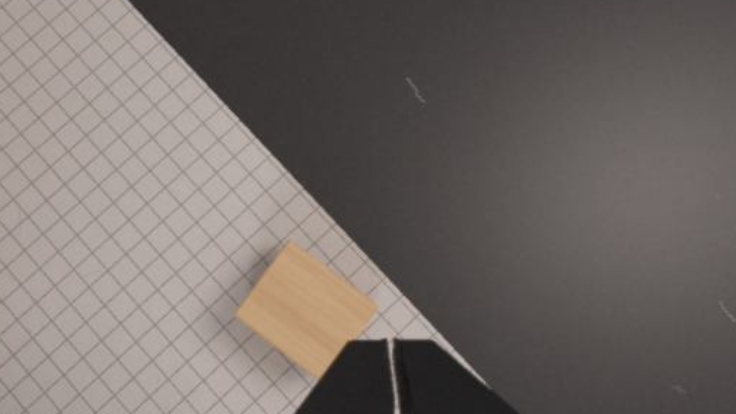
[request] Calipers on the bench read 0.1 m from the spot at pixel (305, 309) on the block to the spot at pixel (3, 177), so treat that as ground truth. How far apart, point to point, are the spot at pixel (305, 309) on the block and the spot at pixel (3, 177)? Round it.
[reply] Straight-line distance, the spot at pixel (305, 309) on the block to the spot at pixel (3, 177): 0.1 m.
